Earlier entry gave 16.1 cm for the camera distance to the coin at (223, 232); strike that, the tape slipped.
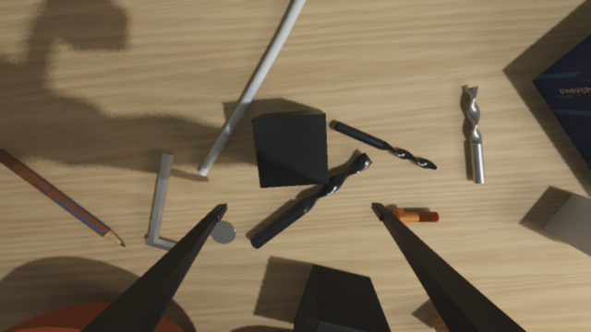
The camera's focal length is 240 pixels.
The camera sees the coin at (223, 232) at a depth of 19.5 cm.
